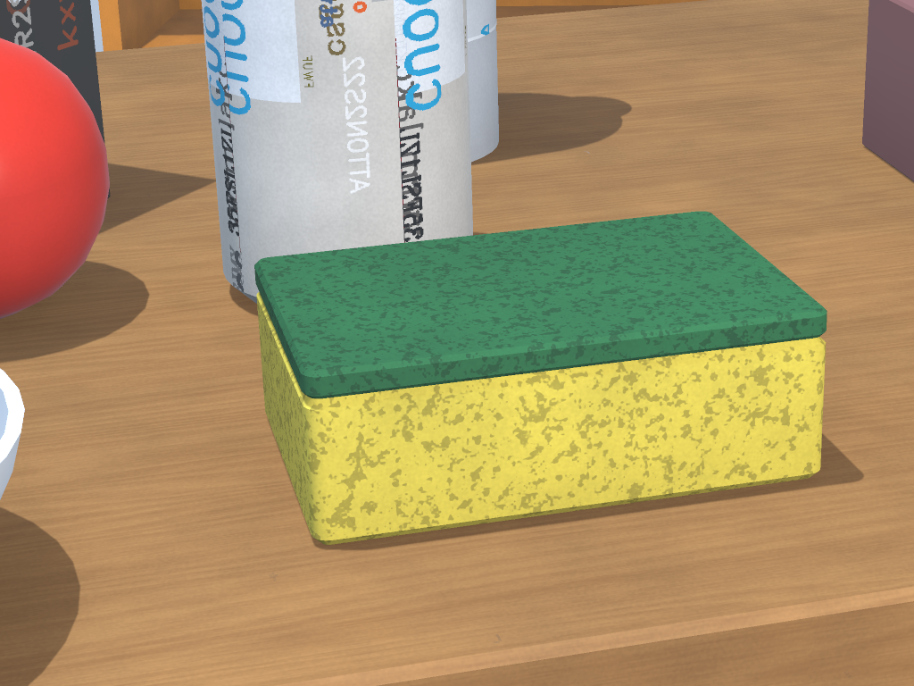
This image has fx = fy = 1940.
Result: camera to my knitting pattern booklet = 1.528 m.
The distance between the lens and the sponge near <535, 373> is 0.388 m.
